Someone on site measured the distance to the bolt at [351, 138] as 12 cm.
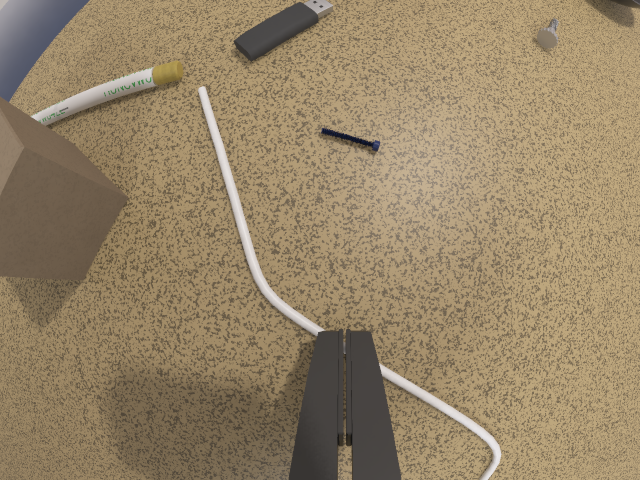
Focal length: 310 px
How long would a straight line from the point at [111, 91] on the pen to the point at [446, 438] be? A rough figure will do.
I get 23 cm.
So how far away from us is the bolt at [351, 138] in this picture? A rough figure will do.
It's 12 cm away.
